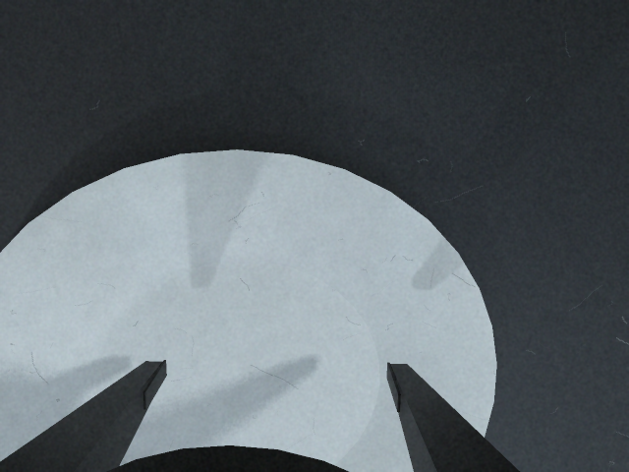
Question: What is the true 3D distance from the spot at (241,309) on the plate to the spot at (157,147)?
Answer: approx 2.6 in

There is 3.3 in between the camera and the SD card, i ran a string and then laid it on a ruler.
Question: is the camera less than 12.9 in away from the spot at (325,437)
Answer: Yes.

